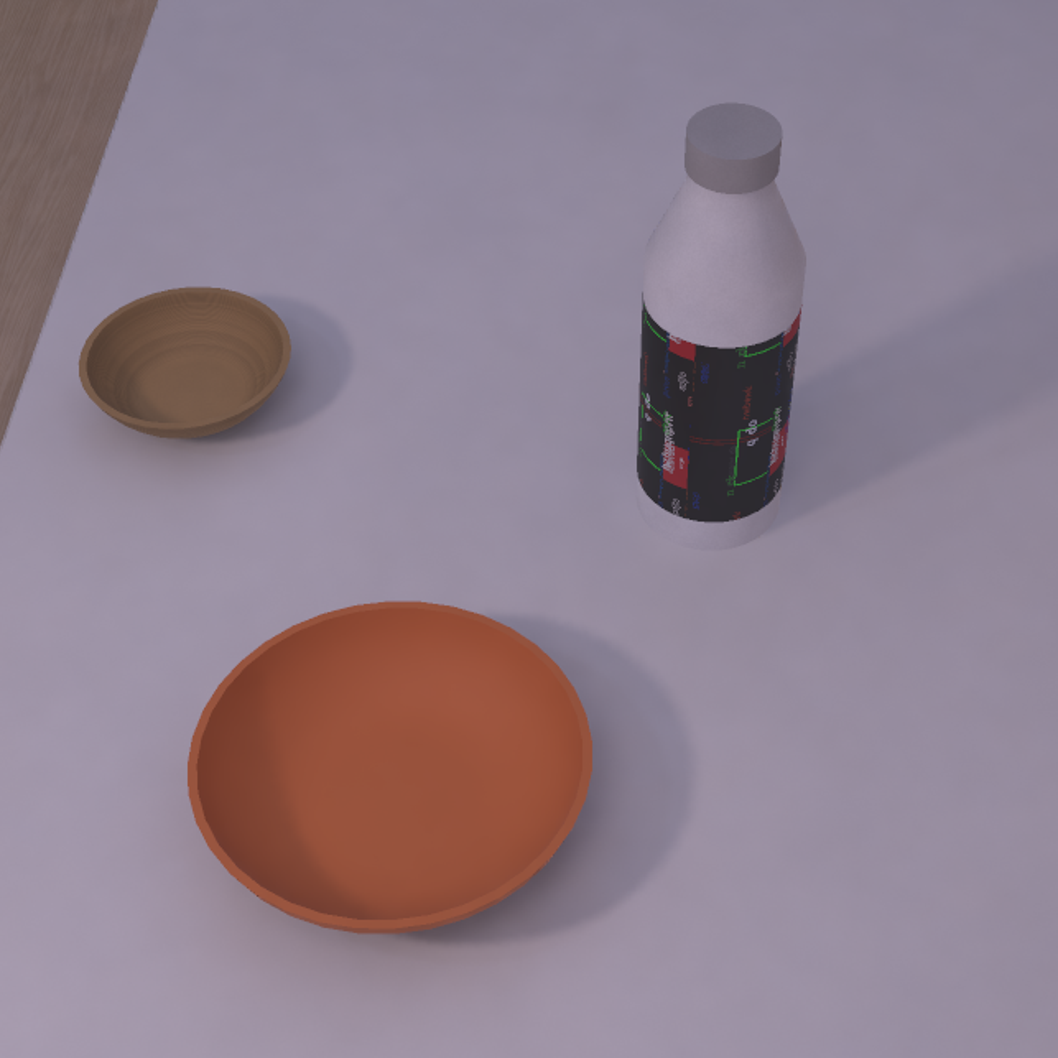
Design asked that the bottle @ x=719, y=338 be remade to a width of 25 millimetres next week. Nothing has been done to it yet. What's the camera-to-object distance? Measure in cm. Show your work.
Real size: about 5.2 cm
Edge pixels: (643, 323), (799, 330)
Apparent size = sqrt((799 - 643)^2 + (330 - 323)^2) = 156 px
Focal length: about 1990 px
Depth = focal length * real size / apparent size = 1990 * 5.2 / 156 = 66.3 cm
